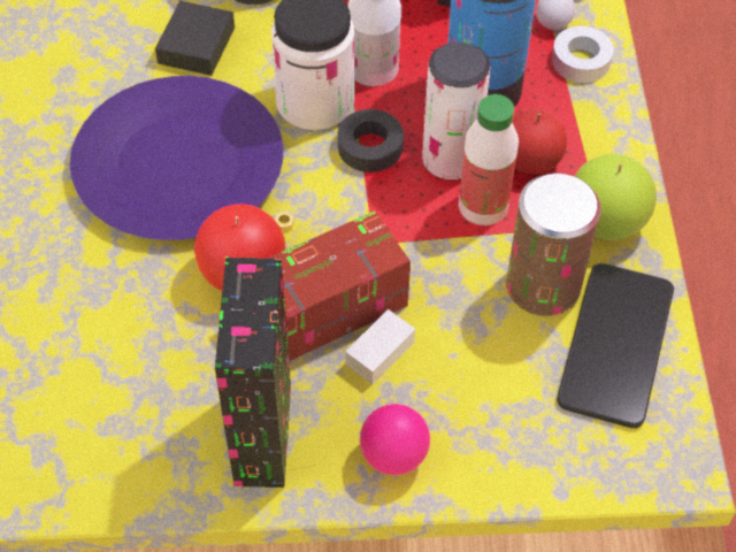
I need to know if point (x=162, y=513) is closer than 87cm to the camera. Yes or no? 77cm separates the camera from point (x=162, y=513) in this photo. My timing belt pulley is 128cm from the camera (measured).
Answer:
yes
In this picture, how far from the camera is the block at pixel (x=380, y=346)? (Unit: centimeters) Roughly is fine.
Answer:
~82cm
